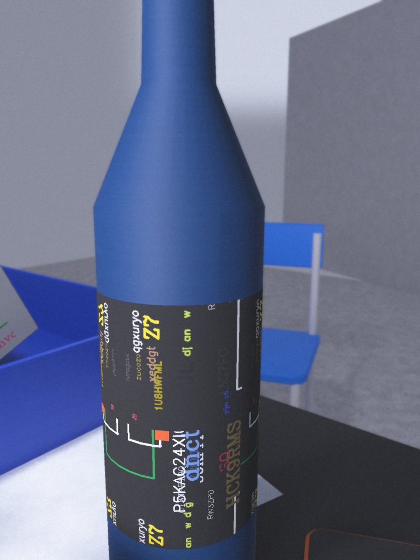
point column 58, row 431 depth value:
36 cm.
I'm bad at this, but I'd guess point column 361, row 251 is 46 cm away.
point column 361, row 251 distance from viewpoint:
477 cm.
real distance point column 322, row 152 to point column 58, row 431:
517 cm.
